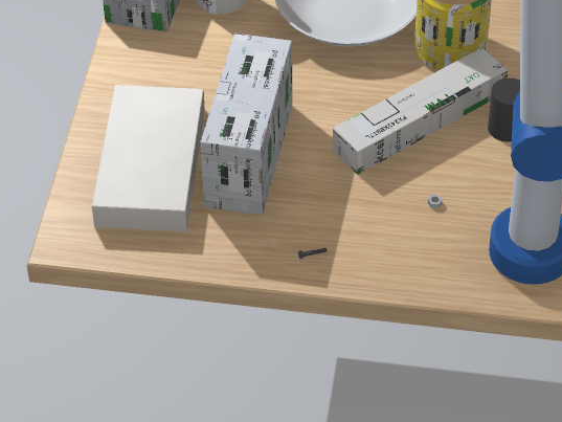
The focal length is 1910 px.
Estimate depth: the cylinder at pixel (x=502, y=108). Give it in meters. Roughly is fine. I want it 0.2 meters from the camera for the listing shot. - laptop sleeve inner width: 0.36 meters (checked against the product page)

I'd say 2 meters.

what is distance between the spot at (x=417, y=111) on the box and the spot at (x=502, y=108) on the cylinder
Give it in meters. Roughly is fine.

Straight line: 0.1 meters.

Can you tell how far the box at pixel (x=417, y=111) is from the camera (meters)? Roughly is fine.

2 meters, roughly.

